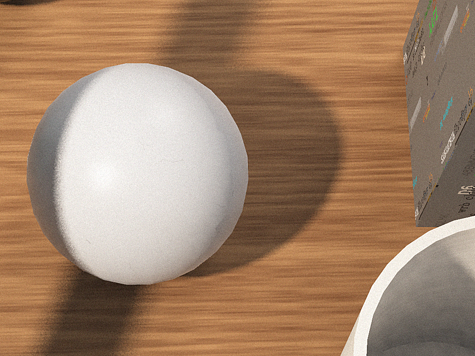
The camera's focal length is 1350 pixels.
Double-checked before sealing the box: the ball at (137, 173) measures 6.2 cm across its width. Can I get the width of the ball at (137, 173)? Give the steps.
Physical size ≈ 6.2 cm (your figure)
No estimate is needed, so the answer is 6.2 cm.
